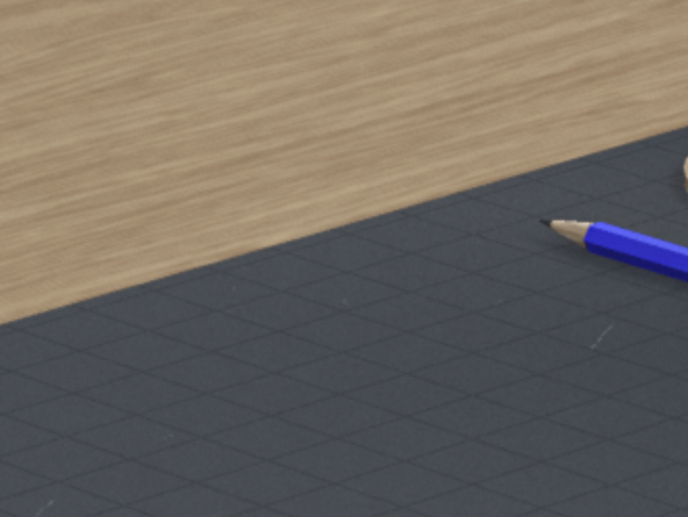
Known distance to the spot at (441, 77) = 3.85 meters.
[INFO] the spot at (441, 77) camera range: 3.85 meters
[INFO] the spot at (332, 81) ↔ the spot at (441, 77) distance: 0.06 meters
